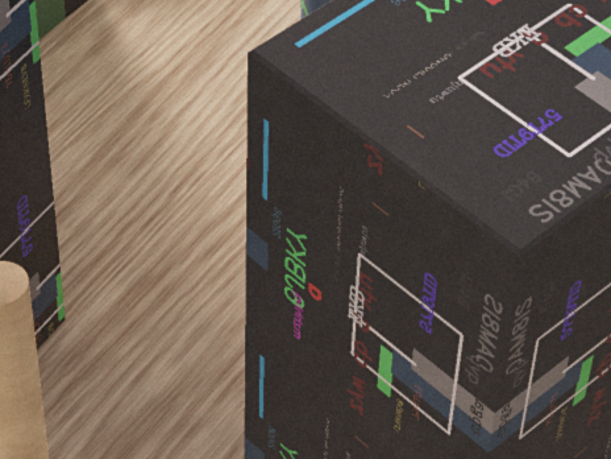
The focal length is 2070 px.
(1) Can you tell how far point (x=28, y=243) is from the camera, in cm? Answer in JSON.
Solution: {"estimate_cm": 55.6}
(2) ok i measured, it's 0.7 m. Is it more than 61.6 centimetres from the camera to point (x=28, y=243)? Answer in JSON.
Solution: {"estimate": true}
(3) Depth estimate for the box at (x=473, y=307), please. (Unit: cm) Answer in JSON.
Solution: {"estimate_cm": 48.4}
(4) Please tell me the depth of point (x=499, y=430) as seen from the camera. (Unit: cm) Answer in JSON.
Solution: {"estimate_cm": 51}
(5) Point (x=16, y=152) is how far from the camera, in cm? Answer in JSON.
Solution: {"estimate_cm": 66.7}
